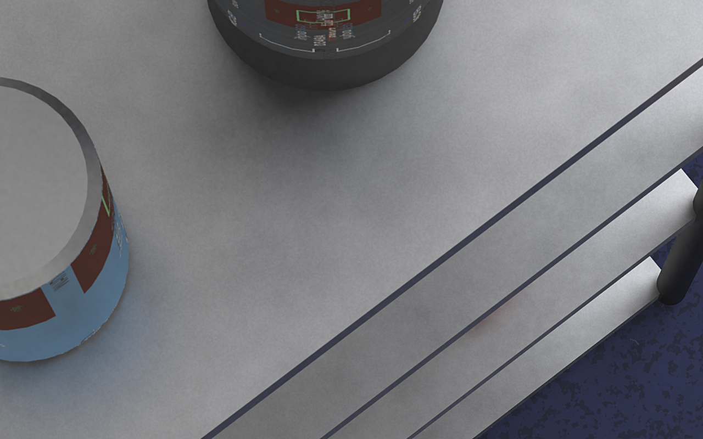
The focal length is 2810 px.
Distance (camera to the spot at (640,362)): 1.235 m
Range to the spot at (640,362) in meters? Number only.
1.235
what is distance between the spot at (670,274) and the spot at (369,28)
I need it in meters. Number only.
0.464
